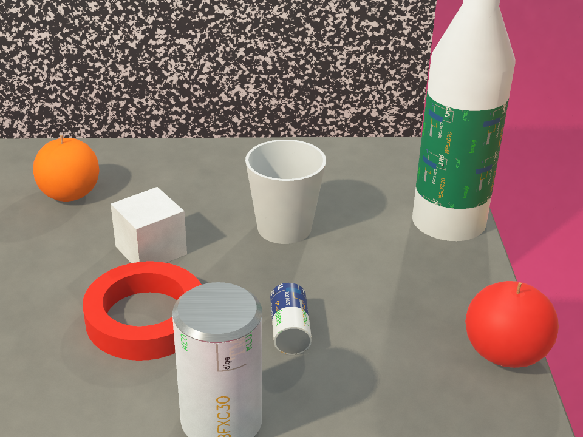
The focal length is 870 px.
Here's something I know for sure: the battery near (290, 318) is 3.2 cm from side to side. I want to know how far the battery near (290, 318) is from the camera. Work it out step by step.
Physical span ~ 3.2 cm (as stated)
Opposite edges: (272, 320), (309, 317)
Span in the image = sqrt((309 - 272)**2 + (320 - 317)**2) = 37 px
Distance = focal length * physical span / span in the image = 870 * 3.2 / 37 = 75.2 cm
